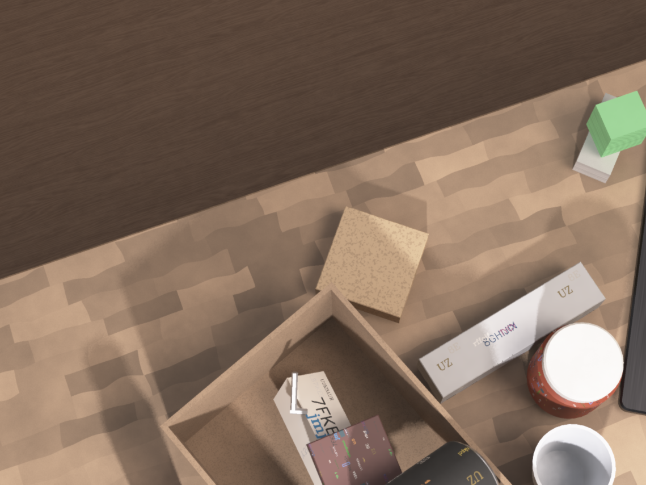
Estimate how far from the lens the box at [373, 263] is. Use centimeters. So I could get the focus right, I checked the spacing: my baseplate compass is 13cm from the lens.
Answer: 126.9cm
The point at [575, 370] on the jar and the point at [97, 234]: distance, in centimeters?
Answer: 128.6cm
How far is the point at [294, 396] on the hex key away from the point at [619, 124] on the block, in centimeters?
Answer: 41.1cm
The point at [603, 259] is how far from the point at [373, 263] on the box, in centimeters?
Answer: 23.4cm
